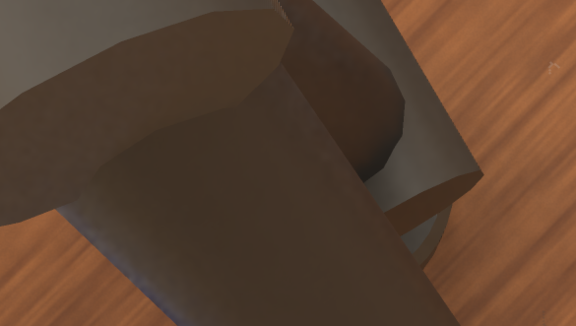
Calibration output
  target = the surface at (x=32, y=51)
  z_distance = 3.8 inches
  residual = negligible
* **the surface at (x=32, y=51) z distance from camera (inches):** 3.8
